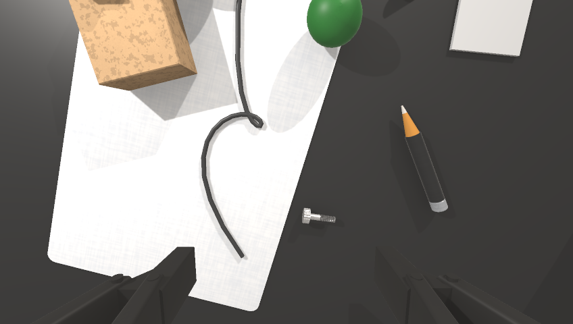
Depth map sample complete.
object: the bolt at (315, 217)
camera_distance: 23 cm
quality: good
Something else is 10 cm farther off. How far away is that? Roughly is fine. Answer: 33 cm.
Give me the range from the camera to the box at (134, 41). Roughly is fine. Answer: 18 cm.
